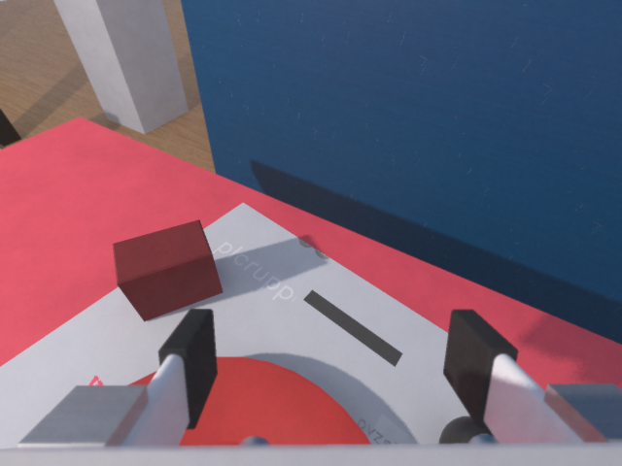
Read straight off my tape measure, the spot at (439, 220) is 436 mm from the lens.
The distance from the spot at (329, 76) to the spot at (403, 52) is 93 mm.
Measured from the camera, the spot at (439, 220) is 436 mm away.
